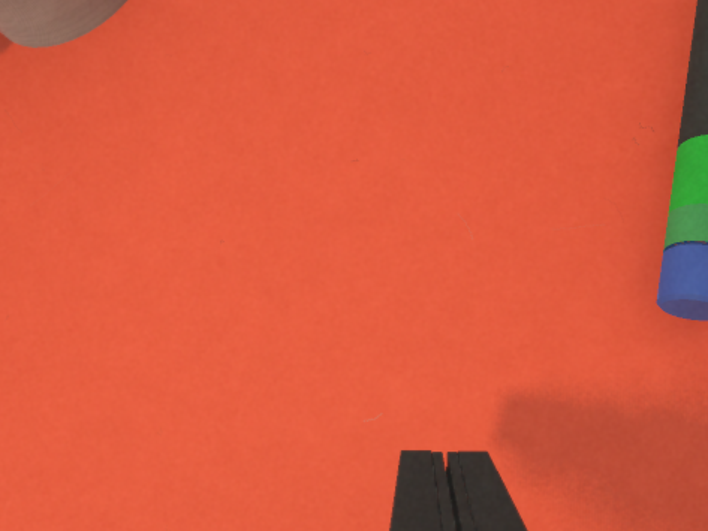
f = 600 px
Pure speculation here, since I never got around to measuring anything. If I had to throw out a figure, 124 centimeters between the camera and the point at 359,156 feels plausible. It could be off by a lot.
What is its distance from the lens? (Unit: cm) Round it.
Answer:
18
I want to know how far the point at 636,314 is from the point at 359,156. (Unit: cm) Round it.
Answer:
9
